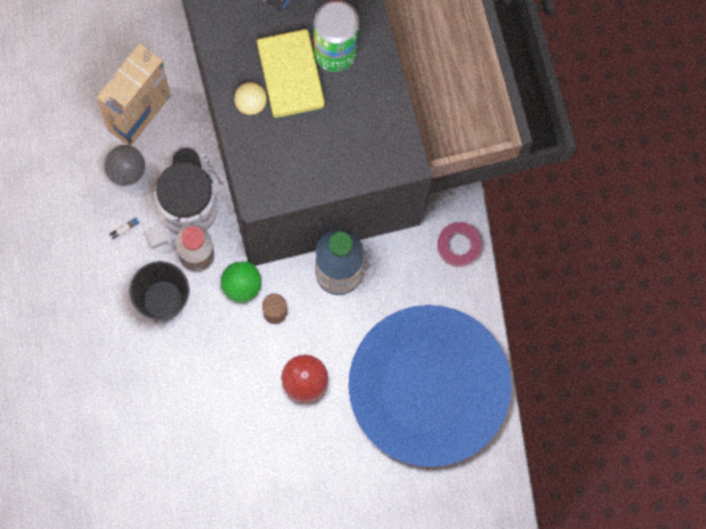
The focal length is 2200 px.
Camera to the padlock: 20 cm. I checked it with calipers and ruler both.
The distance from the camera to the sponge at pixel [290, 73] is 273 cm.
